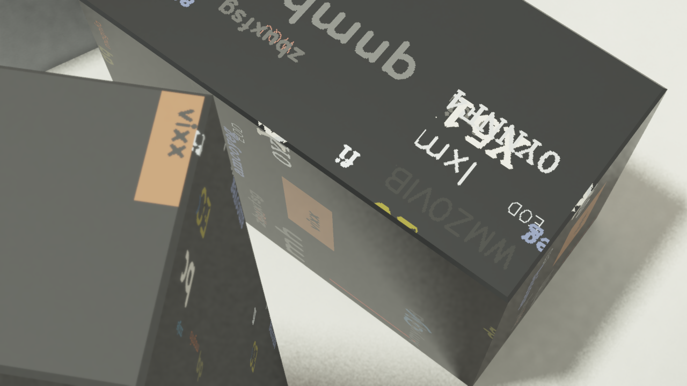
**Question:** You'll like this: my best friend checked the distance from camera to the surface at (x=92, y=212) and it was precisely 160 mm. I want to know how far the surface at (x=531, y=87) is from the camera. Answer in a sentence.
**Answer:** The depth is 301 mm.

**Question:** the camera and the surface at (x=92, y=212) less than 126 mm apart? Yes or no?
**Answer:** No

